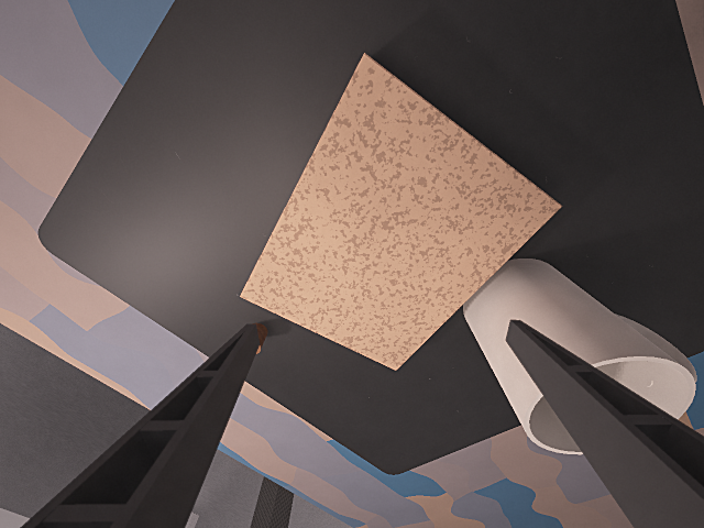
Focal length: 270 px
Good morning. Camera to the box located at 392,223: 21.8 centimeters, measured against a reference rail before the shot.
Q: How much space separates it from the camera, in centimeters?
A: It's 21.8 centimeters.
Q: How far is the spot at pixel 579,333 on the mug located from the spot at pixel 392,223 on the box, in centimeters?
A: I get 14.6 centimeters.
